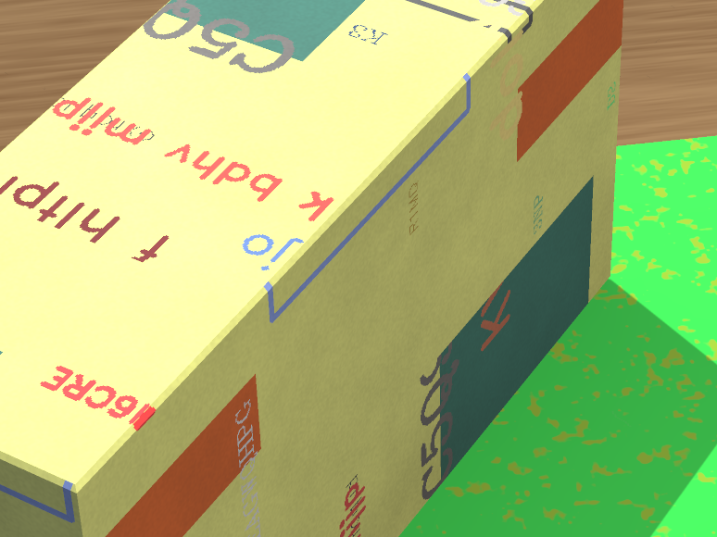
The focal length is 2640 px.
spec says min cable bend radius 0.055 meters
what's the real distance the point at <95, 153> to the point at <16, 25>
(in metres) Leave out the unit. 1.817
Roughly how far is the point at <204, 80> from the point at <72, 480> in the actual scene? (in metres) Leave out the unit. 0.098
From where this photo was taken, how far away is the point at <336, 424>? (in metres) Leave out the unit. 0.464
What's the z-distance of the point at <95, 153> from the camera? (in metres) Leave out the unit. 0.45
